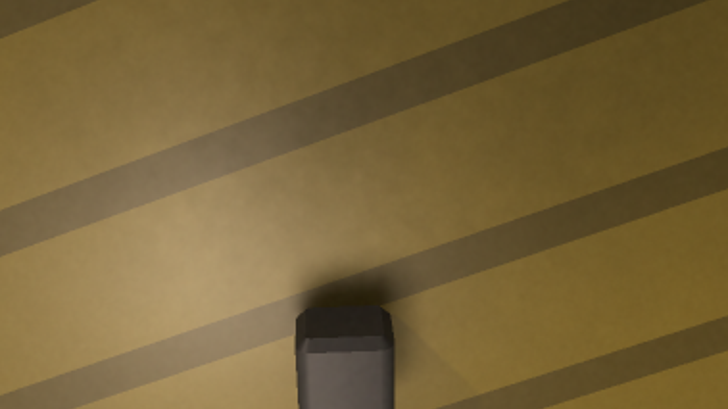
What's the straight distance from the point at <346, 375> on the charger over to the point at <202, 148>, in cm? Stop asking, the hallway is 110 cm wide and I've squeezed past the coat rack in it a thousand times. Somewhere around 6.2 cm.
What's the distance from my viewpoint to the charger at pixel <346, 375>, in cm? That's 19.3 cm.
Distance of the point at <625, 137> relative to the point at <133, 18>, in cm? Somewhere around 11.3 cm.
